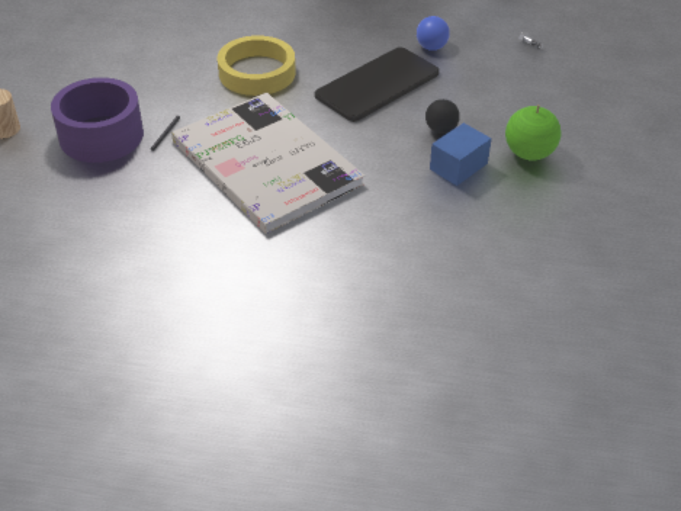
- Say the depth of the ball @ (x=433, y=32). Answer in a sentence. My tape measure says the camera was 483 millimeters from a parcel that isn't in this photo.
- It's roughly 1187 millimeters from the lens.
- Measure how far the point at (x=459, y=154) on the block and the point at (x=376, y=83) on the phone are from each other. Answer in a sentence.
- It's about 192 millimeters.
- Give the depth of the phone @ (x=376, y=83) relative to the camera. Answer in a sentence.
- I'd estimate 1150 millimeters.
